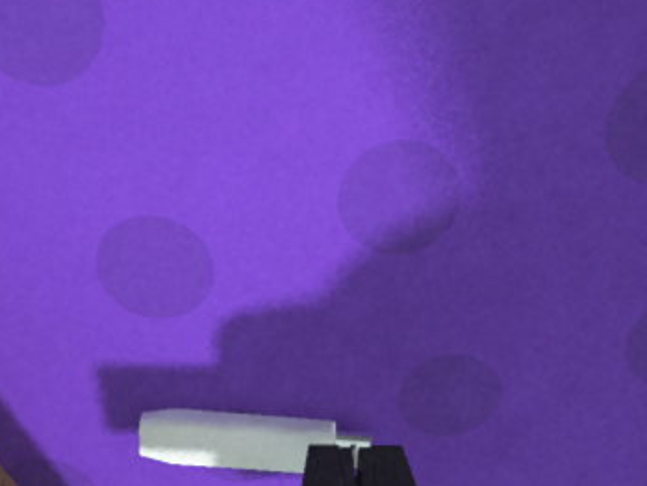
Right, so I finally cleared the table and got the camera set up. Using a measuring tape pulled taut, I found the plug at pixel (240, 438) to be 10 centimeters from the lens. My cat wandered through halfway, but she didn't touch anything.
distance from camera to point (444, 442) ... 11 centimeters.
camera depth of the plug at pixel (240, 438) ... 10 centimeters.
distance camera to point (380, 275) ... 9 centimeters.
